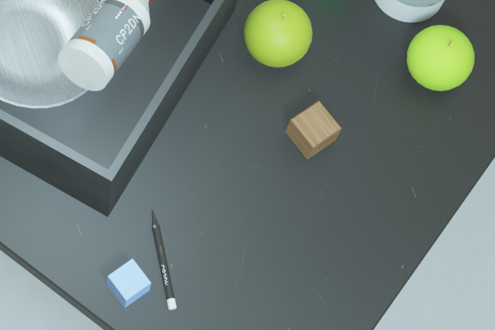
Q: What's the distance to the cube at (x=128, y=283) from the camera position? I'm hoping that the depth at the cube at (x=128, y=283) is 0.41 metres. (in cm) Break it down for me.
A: Physical size: about 3.8 cm
Endpoints: (114, 293), (142, 272)
Apparent size = sqrt((142 - 114)^2 + (293 - 272)^2) = 35 px
Focal length: about 1320 px
Depth = focal length * physical size / apparent size = 1320 * 3.8 / 35 = 143.3 cm
